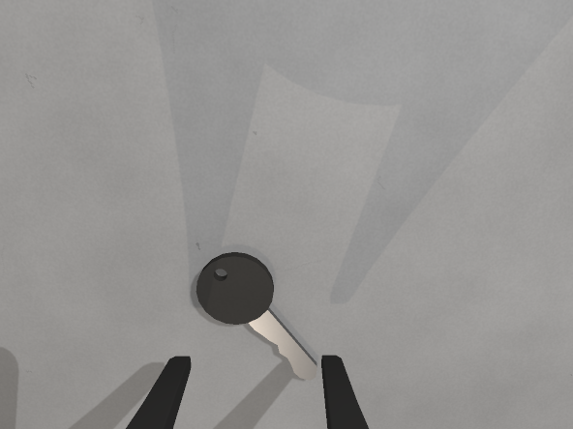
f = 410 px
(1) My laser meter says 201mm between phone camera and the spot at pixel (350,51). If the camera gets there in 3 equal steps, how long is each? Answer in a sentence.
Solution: That would be 67mm.
